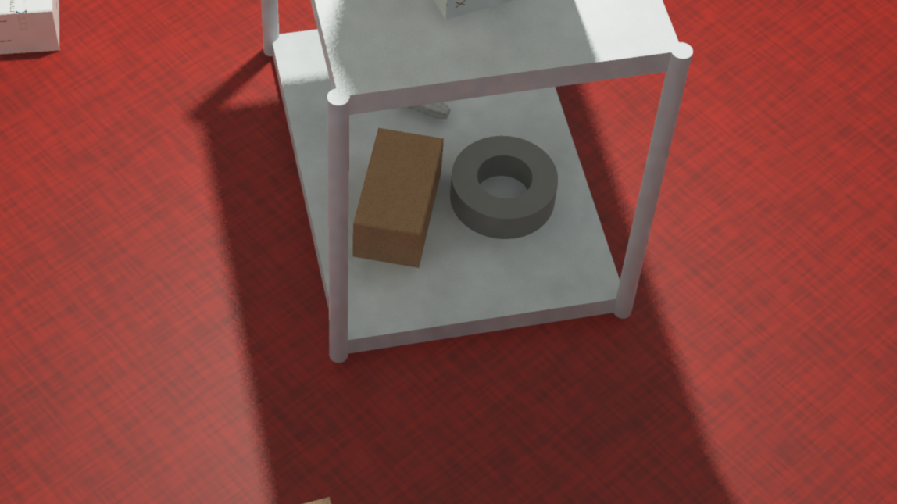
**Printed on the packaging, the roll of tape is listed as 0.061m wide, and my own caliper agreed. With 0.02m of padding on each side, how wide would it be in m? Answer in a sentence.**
That comes to 0.101m.

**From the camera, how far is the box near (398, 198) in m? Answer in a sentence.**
The depth is 1.001m.

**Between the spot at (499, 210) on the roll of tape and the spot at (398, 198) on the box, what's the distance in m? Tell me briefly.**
0.059m

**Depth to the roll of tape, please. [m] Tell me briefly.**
1.014m from the camera.

